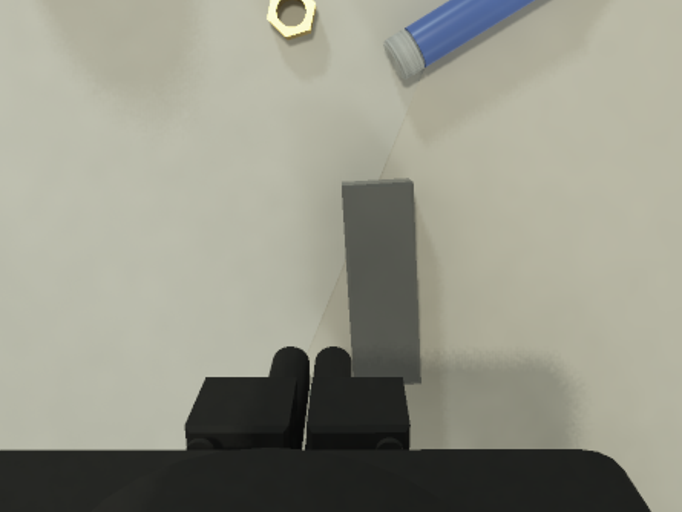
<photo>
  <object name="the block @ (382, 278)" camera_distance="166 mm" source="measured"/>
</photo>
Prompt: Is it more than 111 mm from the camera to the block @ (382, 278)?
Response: yep

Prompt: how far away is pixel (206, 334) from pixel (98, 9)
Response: about 96 mm

